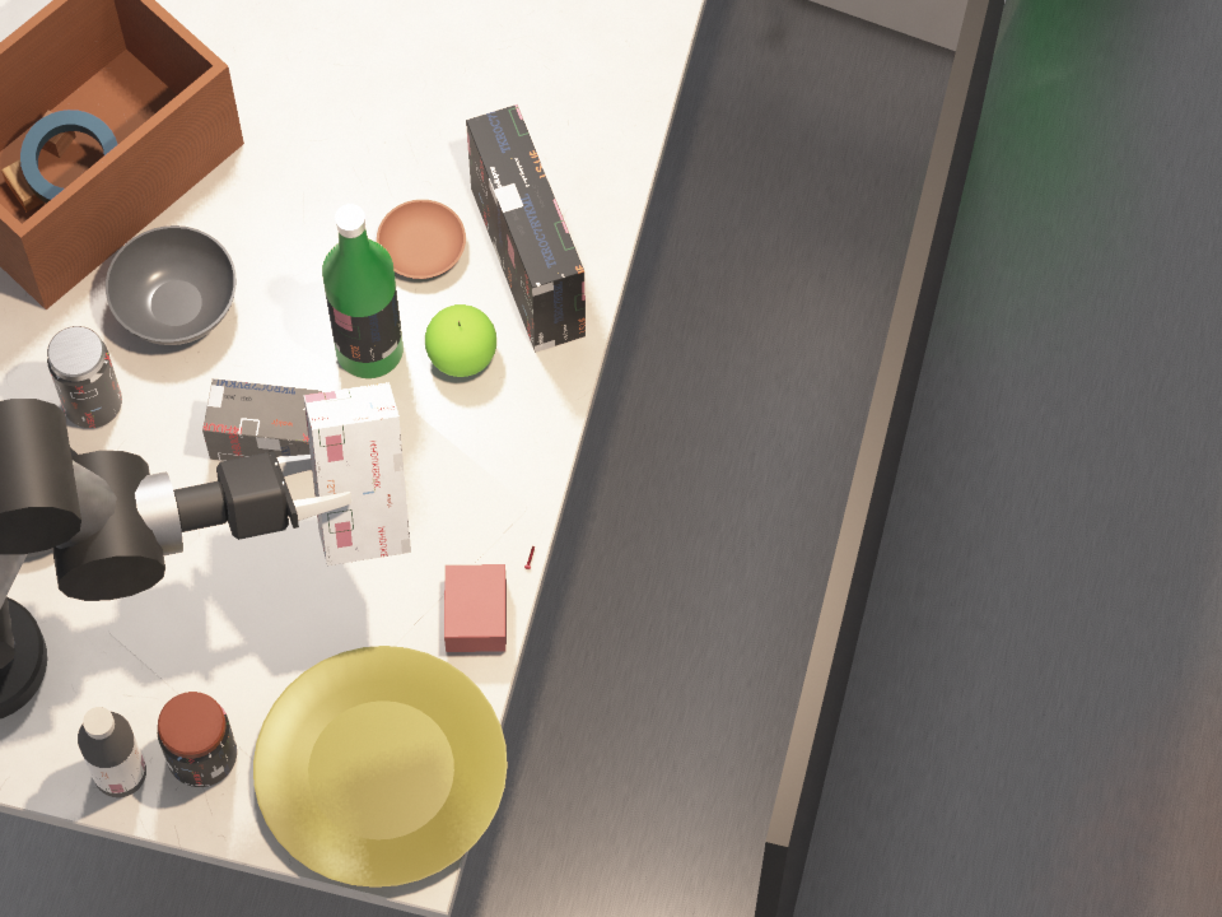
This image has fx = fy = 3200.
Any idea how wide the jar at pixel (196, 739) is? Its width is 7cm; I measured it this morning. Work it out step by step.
Physical size ≈ 7.0 cm (your figure)
There's nothing to calculate: the width is 7.0 cm.
